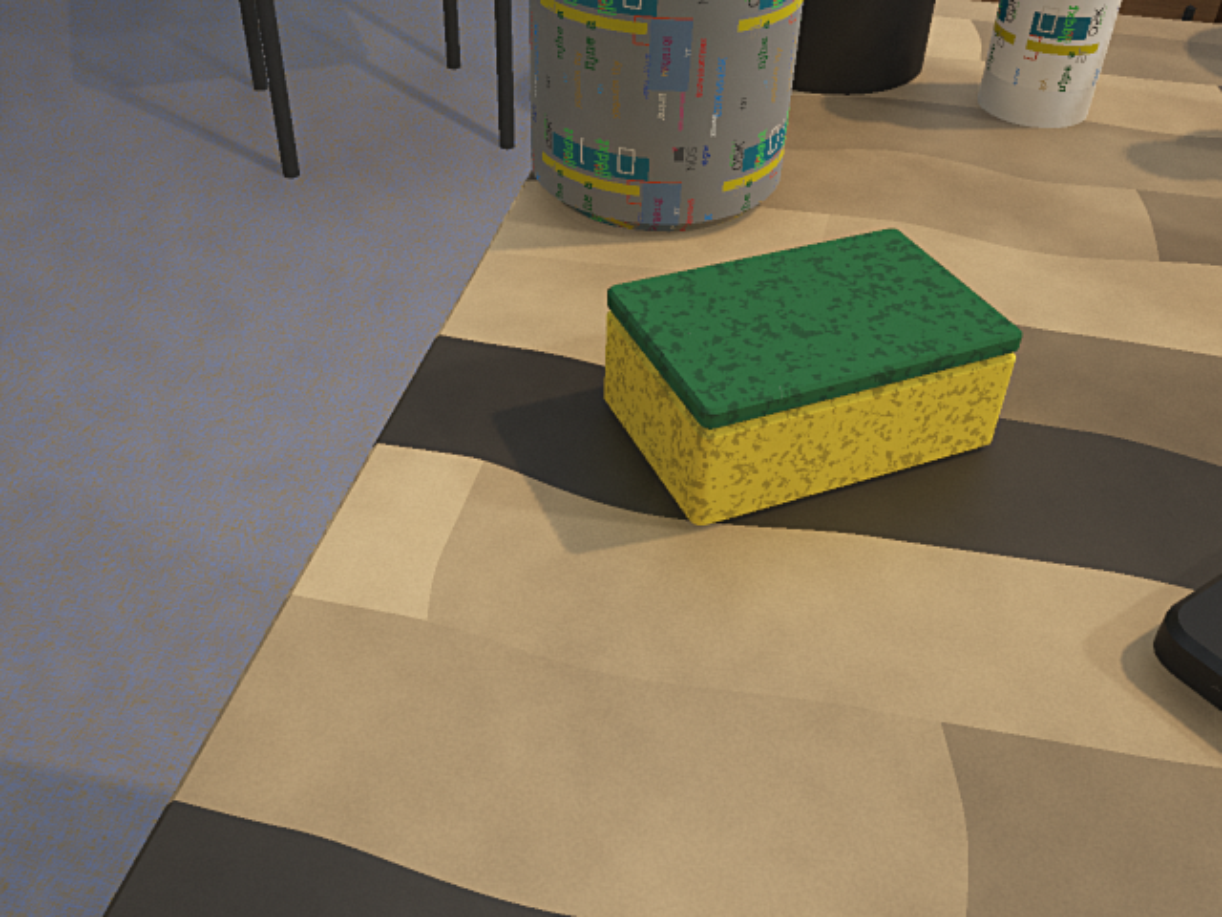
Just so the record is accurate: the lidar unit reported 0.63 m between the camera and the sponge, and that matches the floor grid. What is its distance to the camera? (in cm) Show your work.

Depth ~ 63.0 cm (as stated)
So the depth is 63.0 cm.
